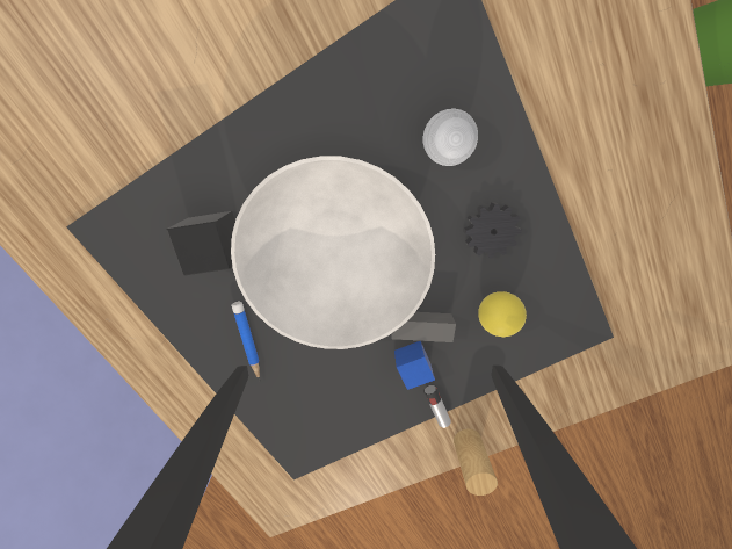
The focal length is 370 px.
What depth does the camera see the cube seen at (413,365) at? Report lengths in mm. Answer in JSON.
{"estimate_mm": 367}
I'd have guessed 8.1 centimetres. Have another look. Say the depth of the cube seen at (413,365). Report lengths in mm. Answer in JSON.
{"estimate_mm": 367}
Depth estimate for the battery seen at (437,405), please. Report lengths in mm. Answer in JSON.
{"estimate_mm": 405}
